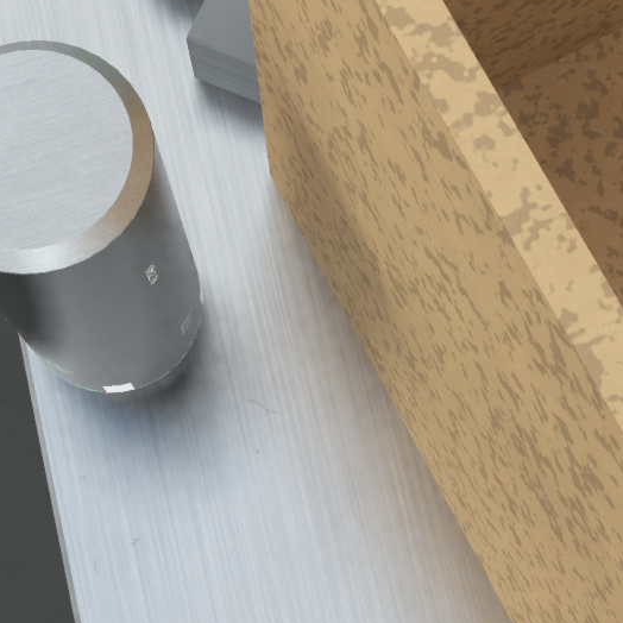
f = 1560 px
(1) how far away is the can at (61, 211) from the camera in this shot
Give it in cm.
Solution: 32.7 cm
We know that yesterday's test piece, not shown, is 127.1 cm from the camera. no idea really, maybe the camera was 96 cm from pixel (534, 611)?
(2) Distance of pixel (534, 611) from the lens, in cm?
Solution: 38.8 cm
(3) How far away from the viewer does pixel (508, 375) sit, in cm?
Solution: 28.3 cm
